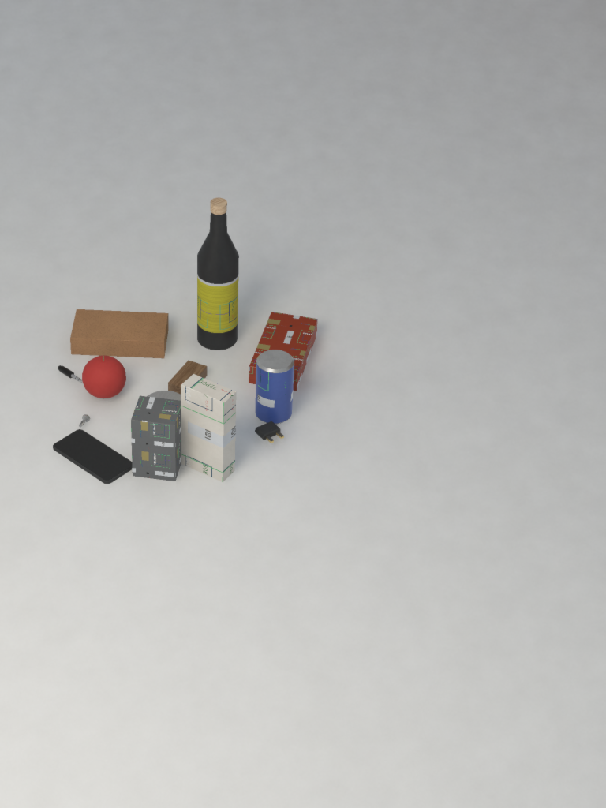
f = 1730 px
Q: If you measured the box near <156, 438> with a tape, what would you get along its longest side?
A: roughly 0.5 feet
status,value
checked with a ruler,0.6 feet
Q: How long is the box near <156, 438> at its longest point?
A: 0.6 feet
